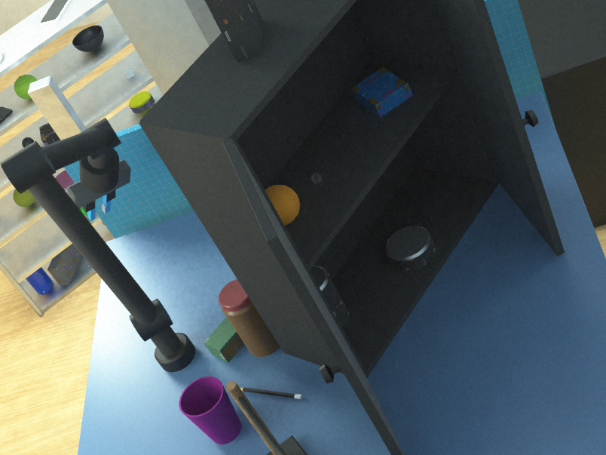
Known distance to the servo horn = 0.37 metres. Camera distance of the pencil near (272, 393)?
around 1.79 metres
